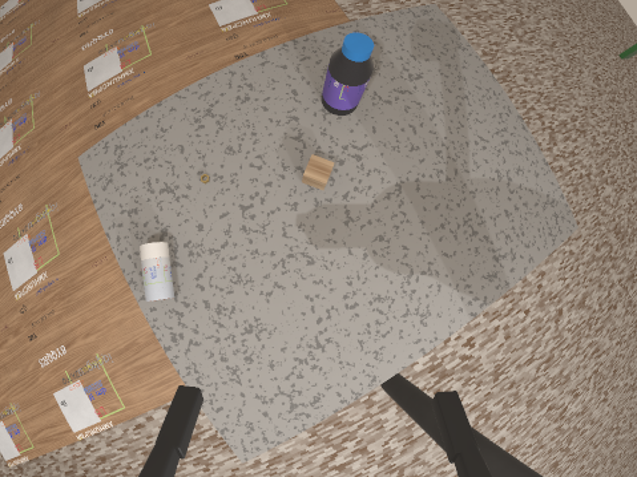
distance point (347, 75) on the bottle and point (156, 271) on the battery 0.283 m
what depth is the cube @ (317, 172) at 0.356 m
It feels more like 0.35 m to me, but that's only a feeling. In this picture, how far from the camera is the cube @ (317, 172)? 0.356 m
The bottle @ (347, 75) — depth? 0.314 m
